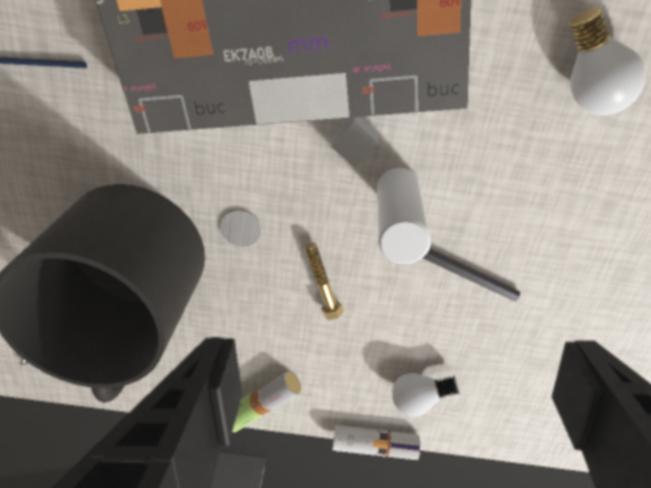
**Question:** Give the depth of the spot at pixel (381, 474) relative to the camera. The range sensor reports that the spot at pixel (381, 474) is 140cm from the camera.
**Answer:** 140cm

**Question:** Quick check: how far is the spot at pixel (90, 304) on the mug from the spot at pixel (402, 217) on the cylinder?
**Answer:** 16cm

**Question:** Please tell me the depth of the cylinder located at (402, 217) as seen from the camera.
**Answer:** 18cm

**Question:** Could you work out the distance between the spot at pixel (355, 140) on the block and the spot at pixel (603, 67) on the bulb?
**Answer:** 9cm

